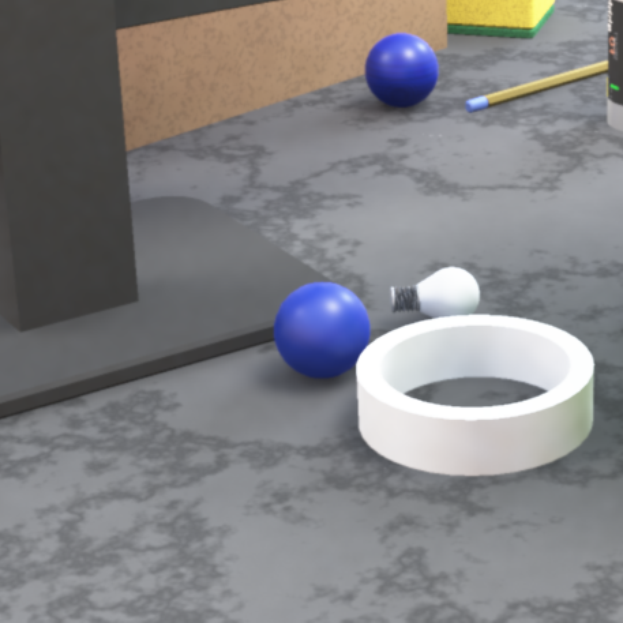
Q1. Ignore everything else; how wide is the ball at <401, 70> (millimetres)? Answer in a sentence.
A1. The ball at <401, 70> has a width of 42 millimetres.

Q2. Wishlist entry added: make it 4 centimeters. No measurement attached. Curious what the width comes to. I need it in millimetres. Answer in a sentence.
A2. Width-wise, the ball at <401, 70> comes in at 42 millimetres.

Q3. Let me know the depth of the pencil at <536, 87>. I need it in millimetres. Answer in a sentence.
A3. Along the camera's viewing axis, the pencil at <536, 87> is 1186 millimetres out.

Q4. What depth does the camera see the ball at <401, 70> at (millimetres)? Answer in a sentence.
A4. The distance between the lens and the ball at <401, 70> is 1141 millimetres.

